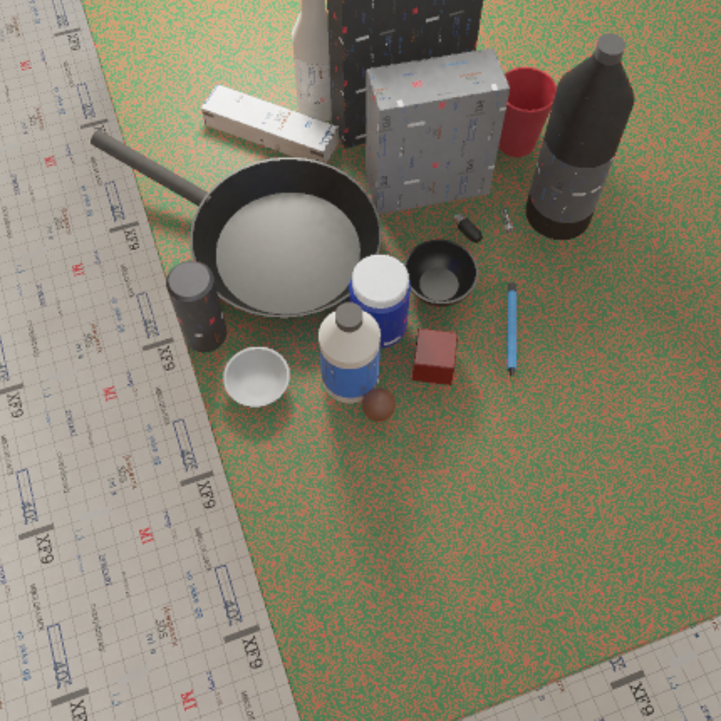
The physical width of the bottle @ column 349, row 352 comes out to 6.3 cm.
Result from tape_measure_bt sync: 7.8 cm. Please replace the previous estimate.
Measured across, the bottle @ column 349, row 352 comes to 7.8 cm.
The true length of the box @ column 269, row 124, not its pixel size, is 23.7 cm.
